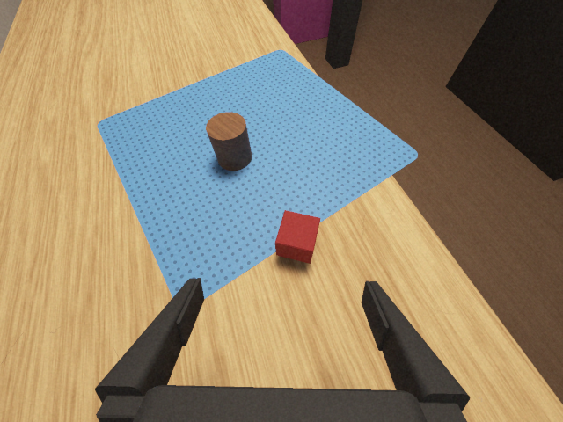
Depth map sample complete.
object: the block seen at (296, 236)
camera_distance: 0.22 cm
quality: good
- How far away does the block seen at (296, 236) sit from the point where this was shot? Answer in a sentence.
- That 0.22 cm doesn't fit this picture. I'd estimate 0.216 meters.
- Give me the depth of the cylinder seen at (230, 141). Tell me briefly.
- Close to 0.257 meters.
